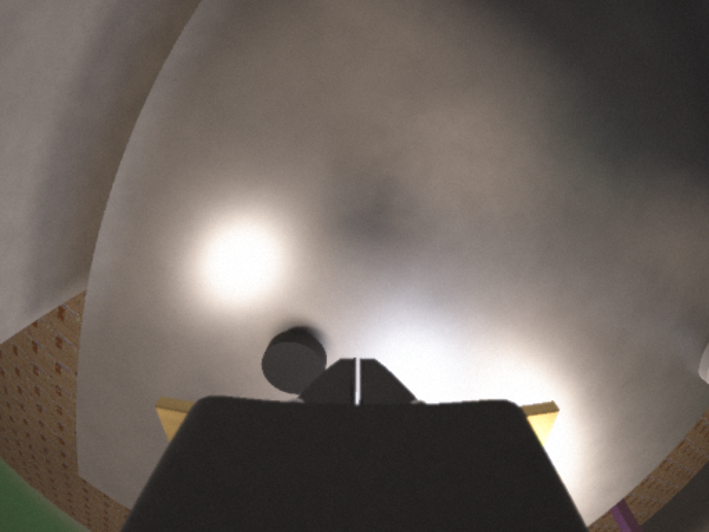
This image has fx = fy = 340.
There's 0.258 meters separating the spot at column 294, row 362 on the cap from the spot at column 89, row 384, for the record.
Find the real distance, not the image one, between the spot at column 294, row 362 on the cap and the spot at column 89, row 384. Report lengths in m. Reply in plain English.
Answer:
It's 0.258 meters.
